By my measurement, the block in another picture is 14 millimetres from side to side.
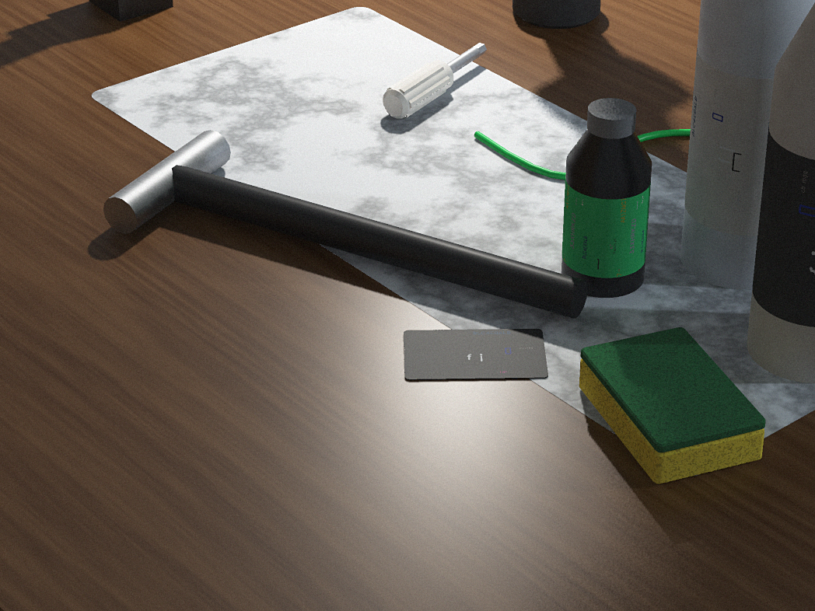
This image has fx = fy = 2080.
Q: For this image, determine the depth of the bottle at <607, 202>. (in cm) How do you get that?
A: True span ≈ 5.2 cm
Endpoints: (565, 195), (649, 200)
Span in pixels = √((649 - 565)² + (200 - 195)²) = 84 px
Depth = focal length · true span / span in pixels = 2080 · 5.2 / 84 = 128.8 cm
